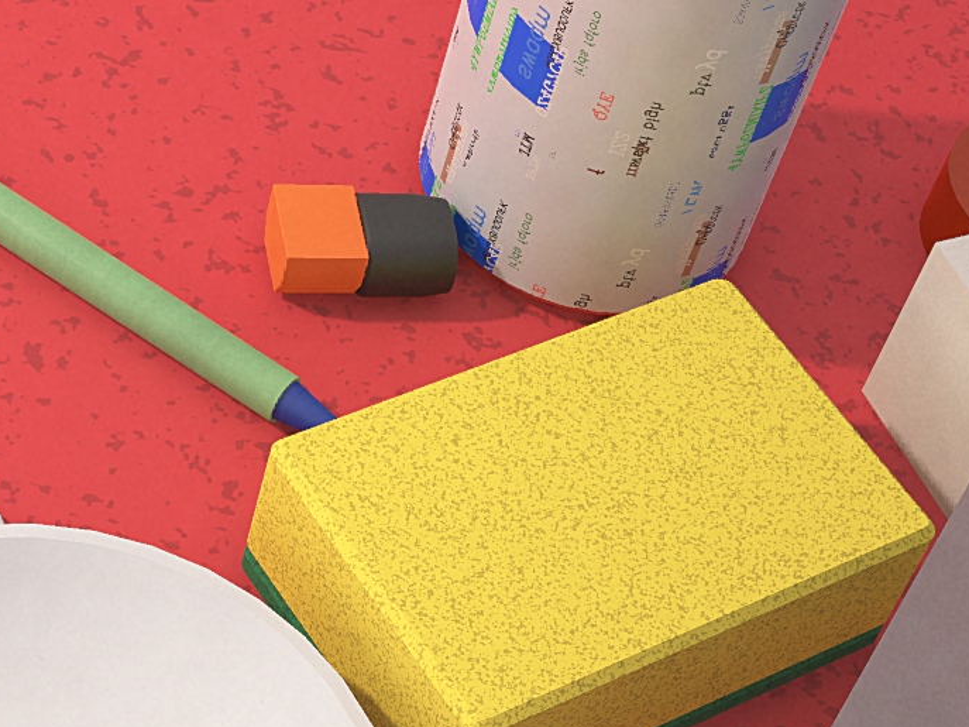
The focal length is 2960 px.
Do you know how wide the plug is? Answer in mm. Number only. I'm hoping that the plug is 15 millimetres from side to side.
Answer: 21
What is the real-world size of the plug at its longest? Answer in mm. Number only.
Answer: 40
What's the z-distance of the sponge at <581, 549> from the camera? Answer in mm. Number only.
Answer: 542
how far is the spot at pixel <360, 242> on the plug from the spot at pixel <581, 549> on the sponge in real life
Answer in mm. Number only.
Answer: 100
